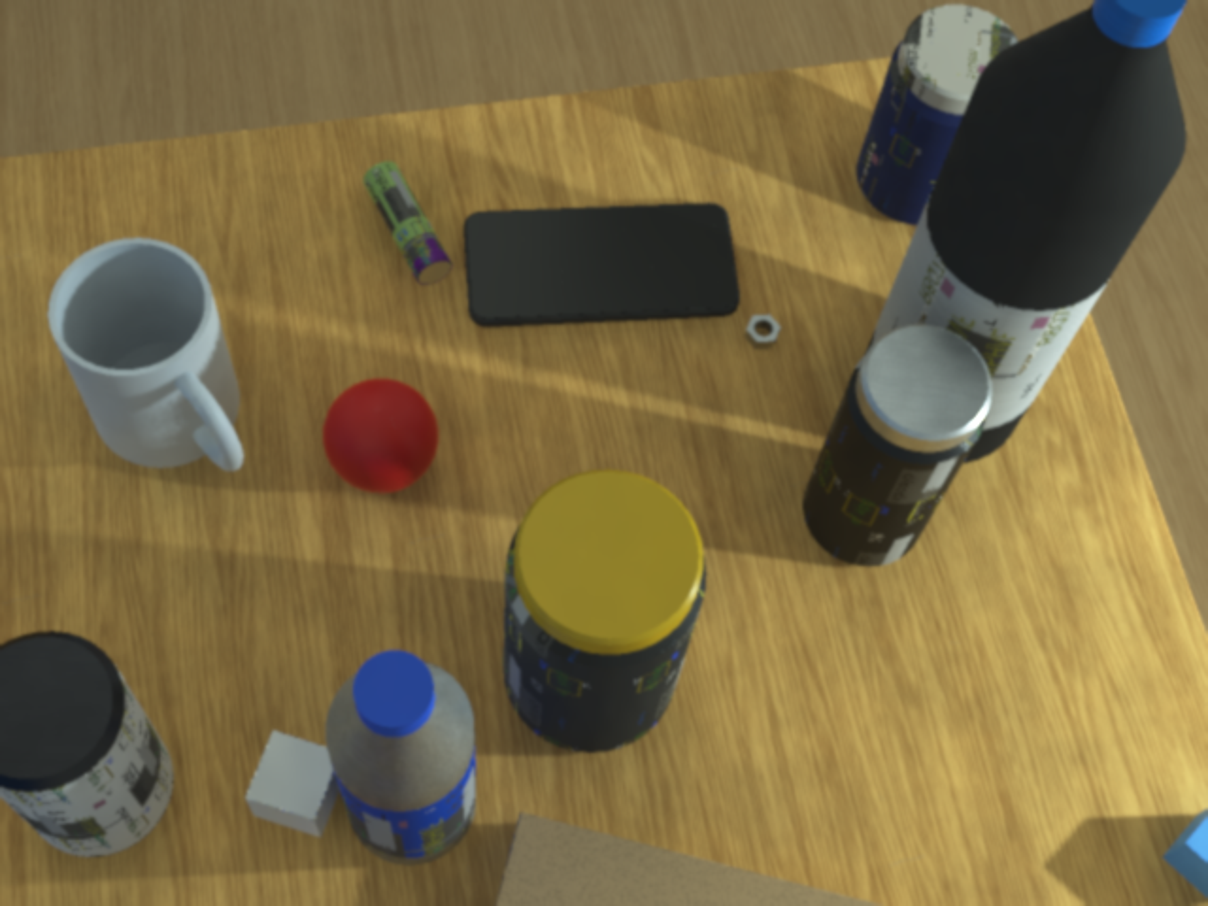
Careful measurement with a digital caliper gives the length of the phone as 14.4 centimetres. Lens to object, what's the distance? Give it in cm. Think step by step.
True size = 14.4 cm (your figure)
Edges: (467, 270), (733, 258)
Size in the image = √((733 − 467)² + (270 − 258)²) = 266 px
Focal length ≈ 1670 px
Depth = focal length × true size ÷ size in the image = 1670 × 14.4 ÷ 266 = 90.4 cm
